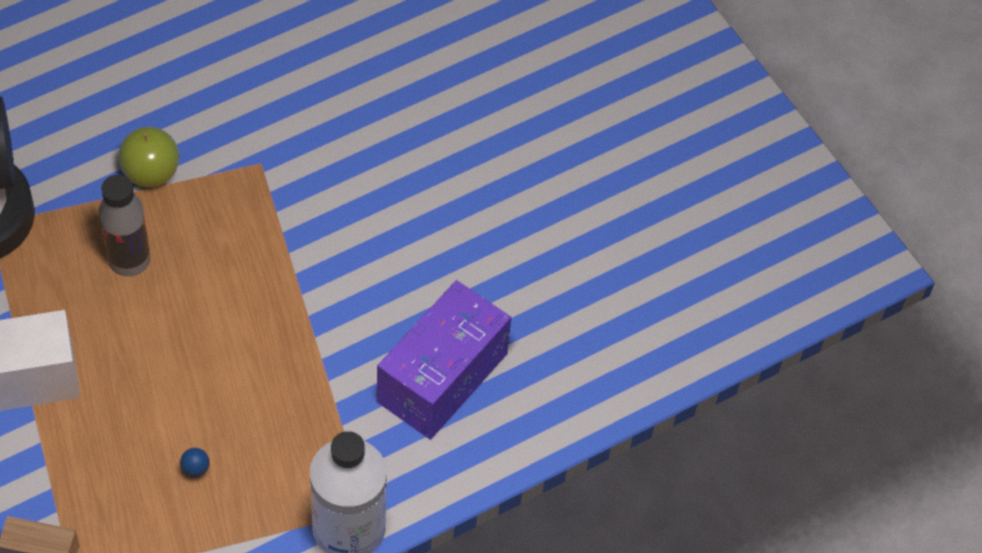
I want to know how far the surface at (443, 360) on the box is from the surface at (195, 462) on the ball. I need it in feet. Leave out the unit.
0.8
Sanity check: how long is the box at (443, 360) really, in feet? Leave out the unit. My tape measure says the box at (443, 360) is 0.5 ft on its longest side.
0.5
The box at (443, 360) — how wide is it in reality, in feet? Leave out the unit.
0.3
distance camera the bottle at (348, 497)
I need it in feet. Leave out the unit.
7
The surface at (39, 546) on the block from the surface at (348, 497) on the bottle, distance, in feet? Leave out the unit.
1.1
